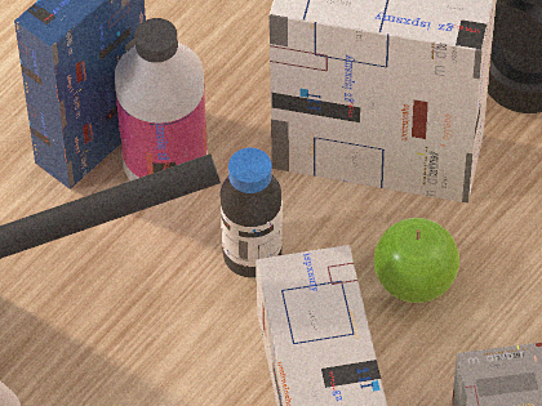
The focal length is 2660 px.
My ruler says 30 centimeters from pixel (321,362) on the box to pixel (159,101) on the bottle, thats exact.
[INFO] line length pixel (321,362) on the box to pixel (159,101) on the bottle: 30 centimeters
